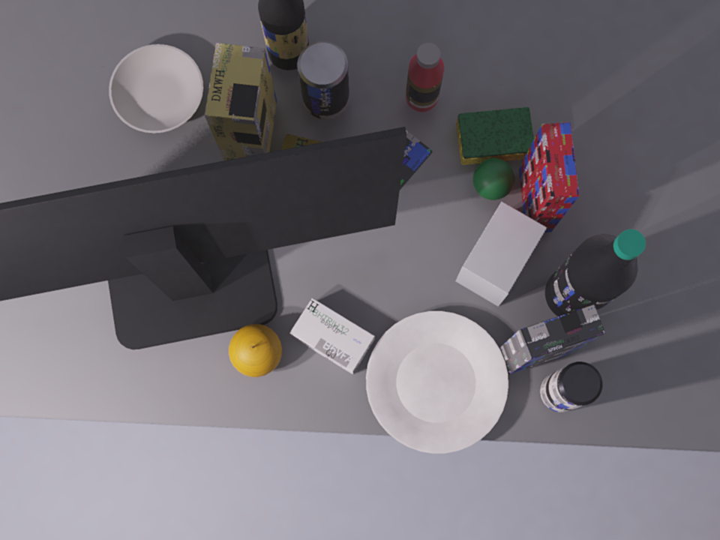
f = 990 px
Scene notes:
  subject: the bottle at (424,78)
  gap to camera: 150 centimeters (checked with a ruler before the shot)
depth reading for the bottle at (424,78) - 150 centimeters
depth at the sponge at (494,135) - 157 centimeters
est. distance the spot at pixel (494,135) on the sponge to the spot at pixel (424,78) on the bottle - 16 centimeters
